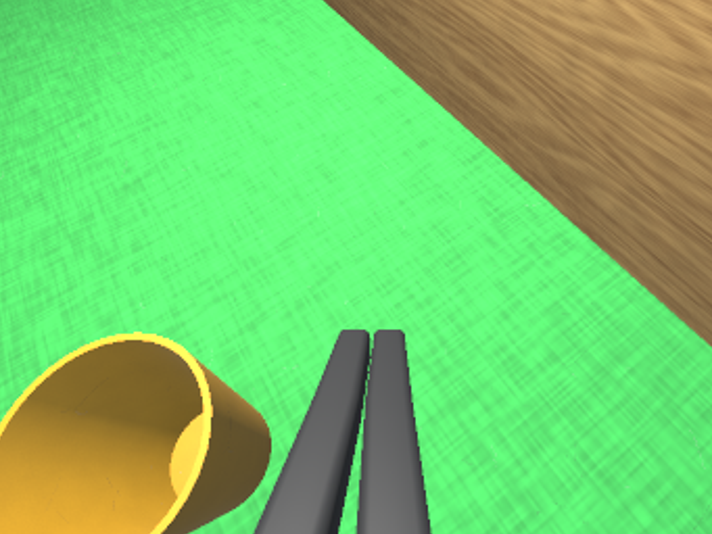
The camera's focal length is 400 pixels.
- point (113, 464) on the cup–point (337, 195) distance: 21.8 cm
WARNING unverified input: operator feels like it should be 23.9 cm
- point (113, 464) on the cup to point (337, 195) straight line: 21.8 cm
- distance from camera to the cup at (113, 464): 22.5 cm
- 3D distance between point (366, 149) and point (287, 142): 7.4 cm
